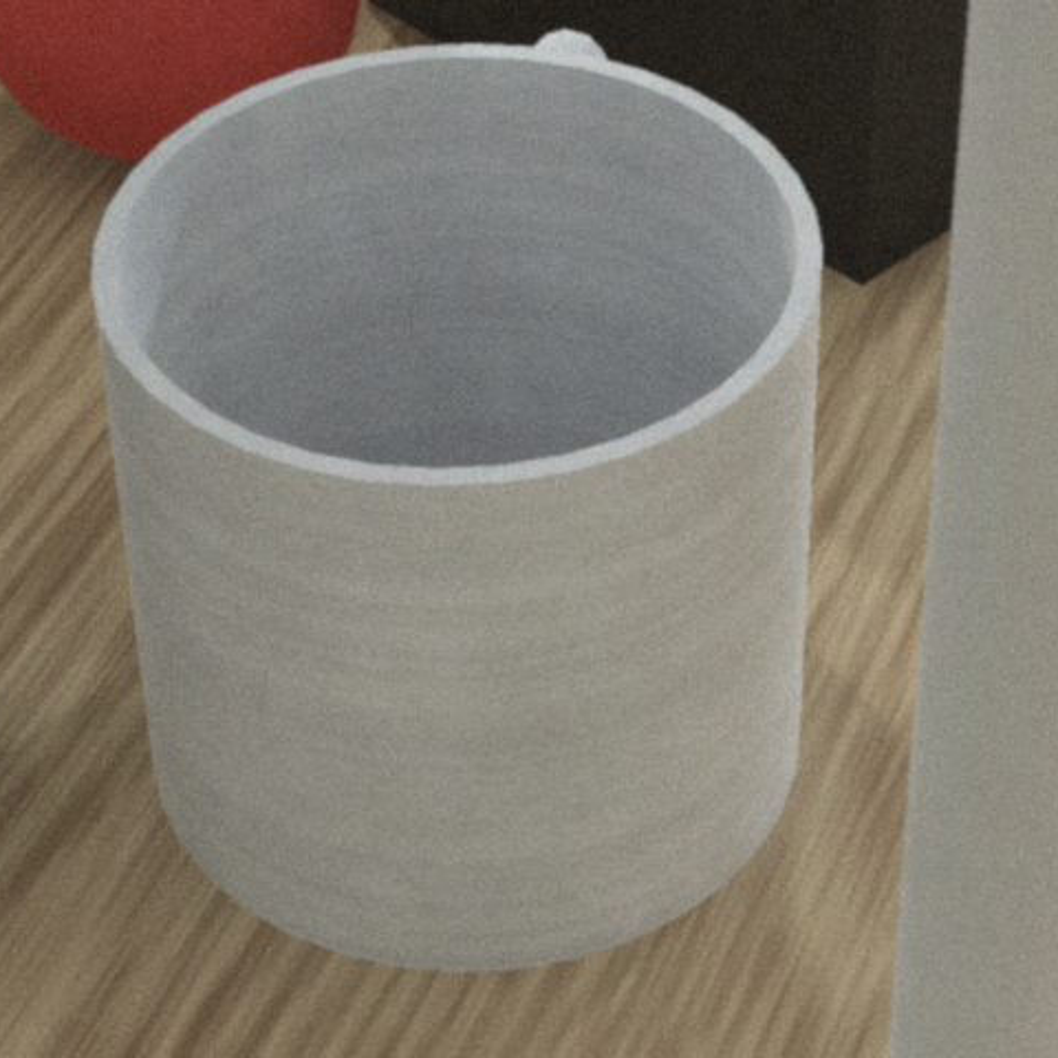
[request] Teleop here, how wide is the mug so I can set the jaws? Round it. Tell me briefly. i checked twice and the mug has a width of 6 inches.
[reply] The width across the mug works out to 6 inches.
